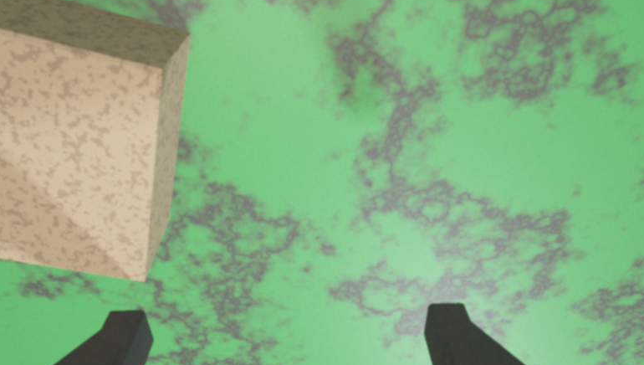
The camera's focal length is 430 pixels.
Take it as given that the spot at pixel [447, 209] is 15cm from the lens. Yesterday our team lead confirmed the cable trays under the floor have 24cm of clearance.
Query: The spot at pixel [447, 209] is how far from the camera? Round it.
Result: 15cm.
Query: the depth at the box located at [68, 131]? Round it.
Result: 9cm.
